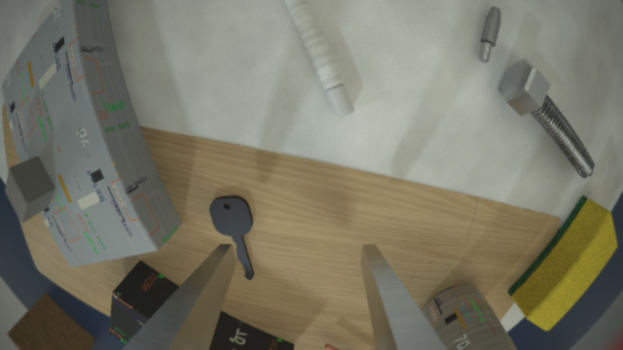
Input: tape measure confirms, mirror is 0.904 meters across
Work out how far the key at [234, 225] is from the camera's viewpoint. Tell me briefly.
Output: It's about 0.137 meters away.
